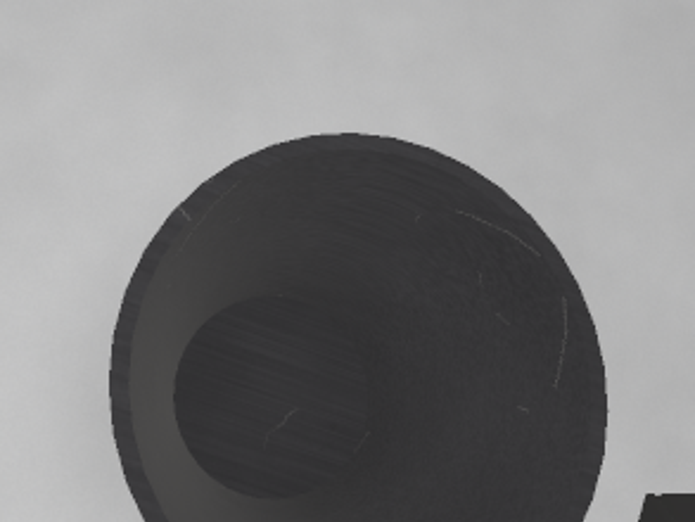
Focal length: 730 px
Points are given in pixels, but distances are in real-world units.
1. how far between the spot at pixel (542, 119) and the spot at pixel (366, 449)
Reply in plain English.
4.7 inches
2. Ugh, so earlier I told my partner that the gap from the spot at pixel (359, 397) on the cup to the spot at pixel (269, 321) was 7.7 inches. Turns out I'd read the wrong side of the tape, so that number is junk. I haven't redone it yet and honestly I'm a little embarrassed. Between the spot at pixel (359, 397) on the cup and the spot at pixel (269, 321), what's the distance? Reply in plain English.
About 1.2 inches.
